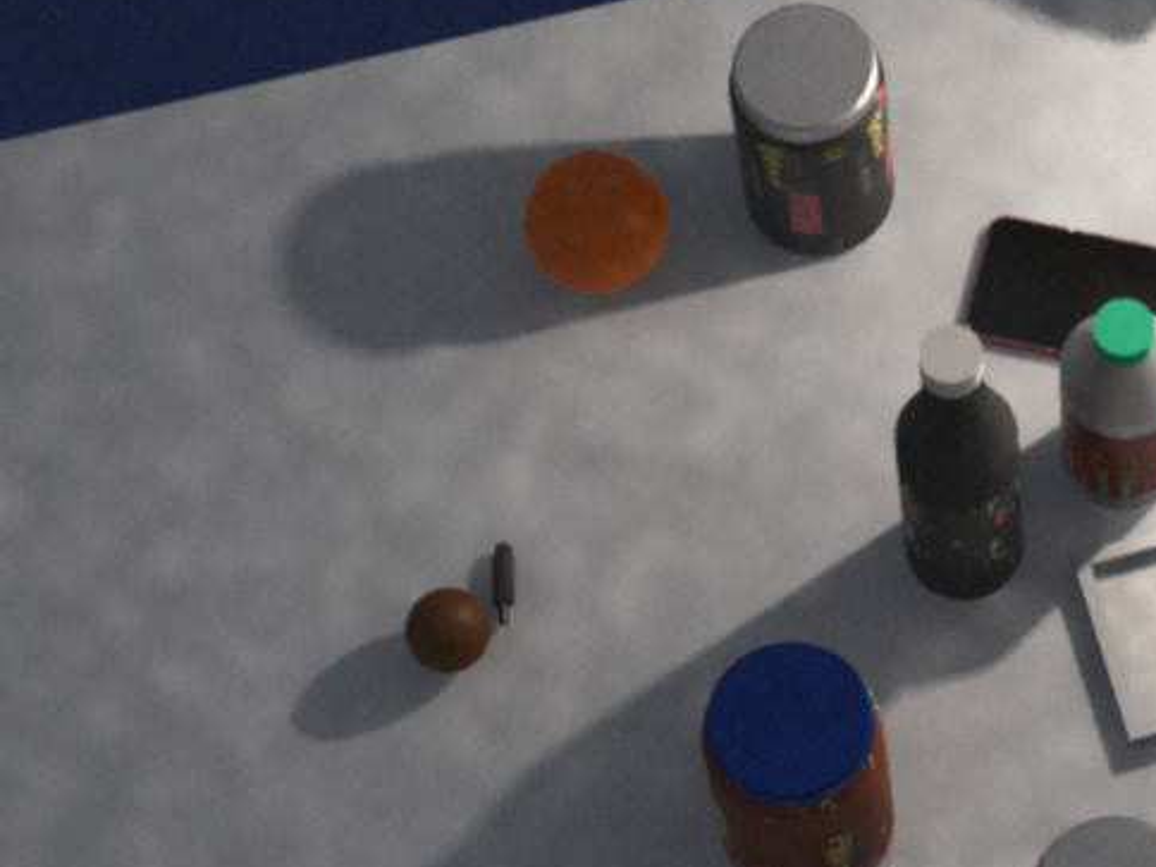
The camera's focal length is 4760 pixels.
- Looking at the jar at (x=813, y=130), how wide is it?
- roughly 0.08 meters
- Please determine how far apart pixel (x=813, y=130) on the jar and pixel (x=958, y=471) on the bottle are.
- Around 0.2 meters, point to point.
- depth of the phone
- Estimated at 2.46 meters.
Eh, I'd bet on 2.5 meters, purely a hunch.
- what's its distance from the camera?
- Roughly 2.46 meters from the viewpoint.
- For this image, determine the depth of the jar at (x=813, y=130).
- Somewhere near 2.35 meters.
